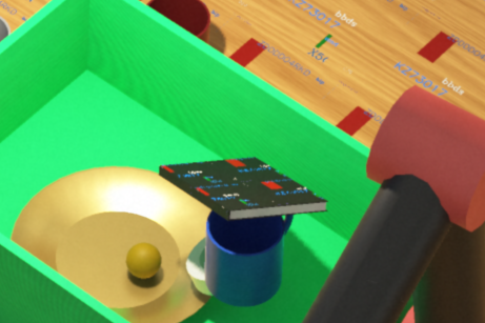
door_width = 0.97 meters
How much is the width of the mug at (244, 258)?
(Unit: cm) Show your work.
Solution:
Distance from the camera ≈ 400.0 cm
Opposite edges: (205, 257), (282, 261)
Size in pixels = sqrt((282 - 205)^2 + (261 - 257)^2) = 77 px
Focal length ≈ 3470 px
True size = distance from the camera * size in pixels / focal length = 400.0 * 77 / 3470 = 8.9 cm
